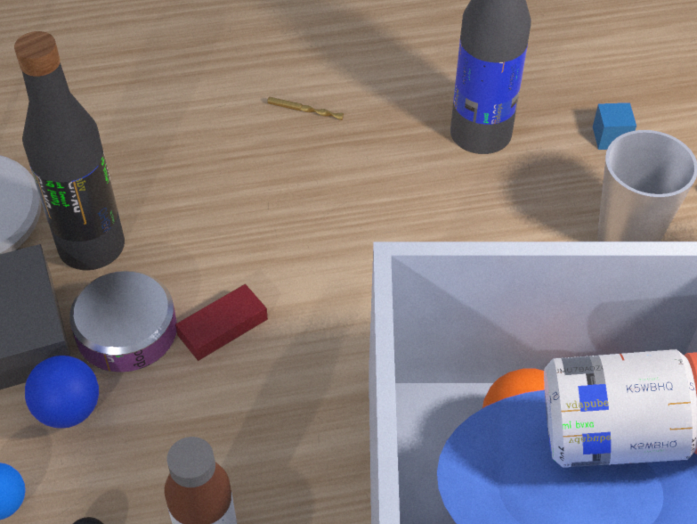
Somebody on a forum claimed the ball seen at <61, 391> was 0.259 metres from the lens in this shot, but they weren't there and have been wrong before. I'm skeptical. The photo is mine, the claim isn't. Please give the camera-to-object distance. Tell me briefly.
Roughly 0.855 metres.
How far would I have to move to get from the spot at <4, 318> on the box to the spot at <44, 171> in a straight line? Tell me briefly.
That's roughly 0.124 metres.
